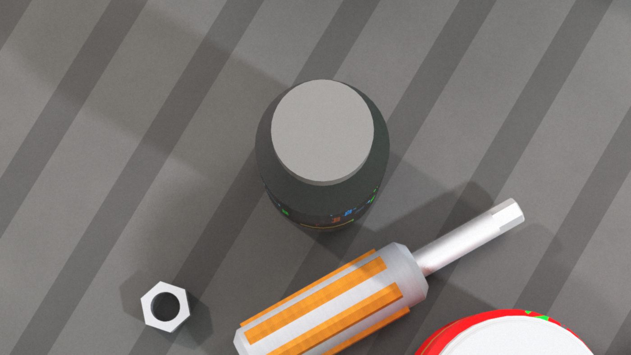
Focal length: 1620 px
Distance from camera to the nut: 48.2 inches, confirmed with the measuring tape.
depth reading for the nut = 48.2 inches
